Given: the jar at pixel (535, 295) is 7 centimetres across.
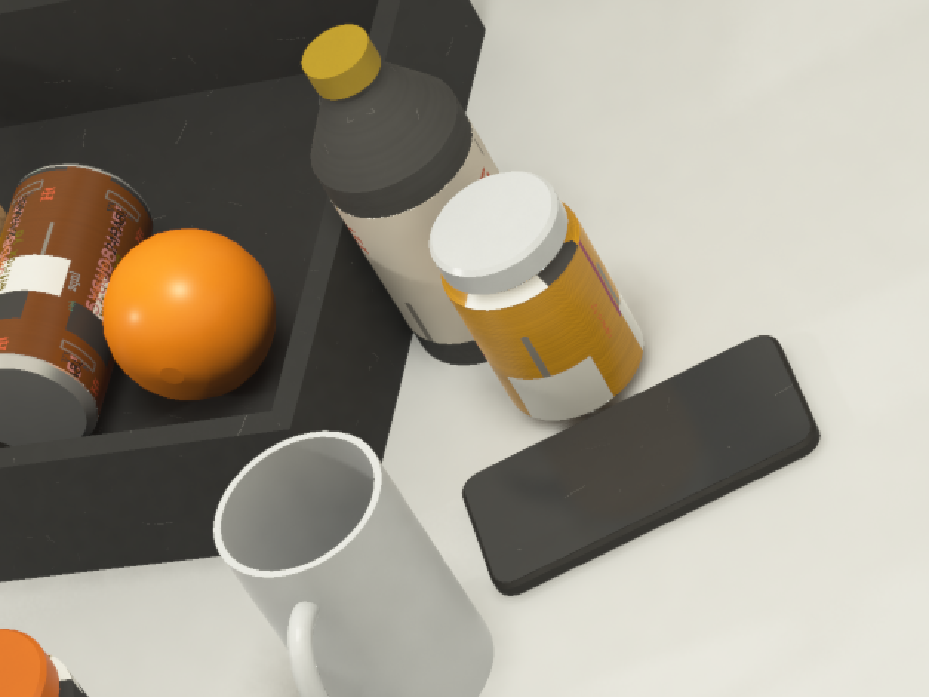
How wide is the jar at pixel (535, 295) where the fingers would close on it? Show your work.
Physical span = 7.0 cm (given)
Answer: 7.0 cm
